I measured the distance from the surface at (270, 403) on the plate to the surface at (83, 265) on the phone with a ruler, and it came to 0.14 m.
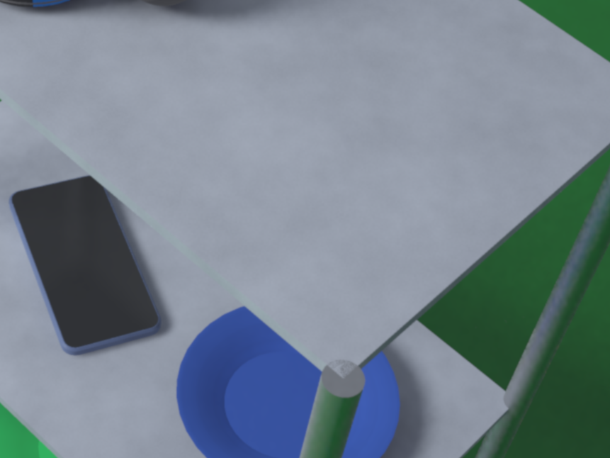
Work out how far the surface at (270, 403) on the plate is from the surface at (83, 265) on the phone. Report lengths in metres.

The straight-line distance between the surface at (270, 403) on the plate and the surface at (83, 265) on the phone is 0.14 m.

